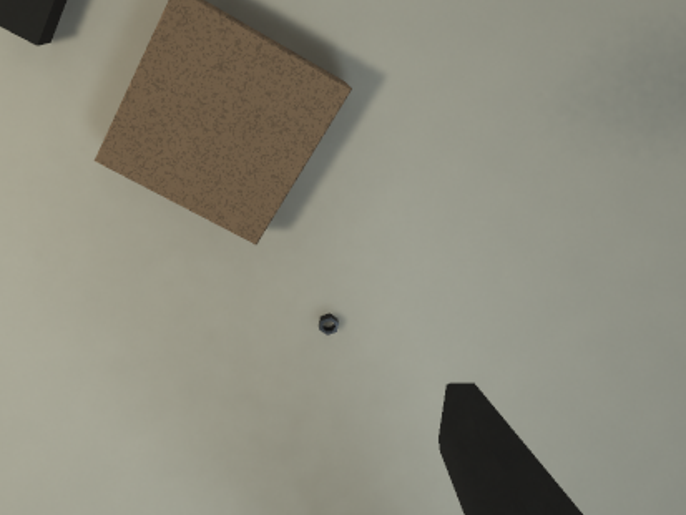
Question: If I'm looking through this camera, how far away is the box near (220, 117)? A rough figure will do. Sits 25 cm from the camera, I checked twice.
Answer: 25 cm

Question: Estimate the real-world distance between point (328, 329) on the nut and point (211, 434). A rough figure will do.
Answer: About 10 cm

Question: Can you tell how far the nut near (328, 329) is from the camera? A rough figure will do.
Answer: About 32 cm

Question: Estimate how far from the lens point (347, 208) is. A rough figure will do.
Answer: About 30 cm

